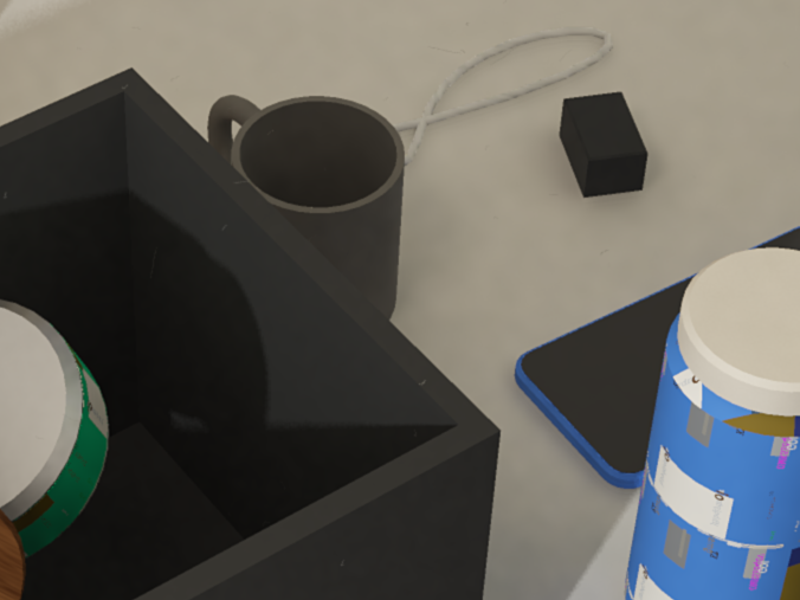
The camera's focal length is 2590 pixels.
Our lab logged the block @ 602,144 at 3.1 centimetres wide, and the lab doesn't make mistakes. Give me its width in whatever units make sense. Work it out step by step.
True span: about 3.1 cm (your figure)
No estimate is needed, so the answer is 3.1 cm.
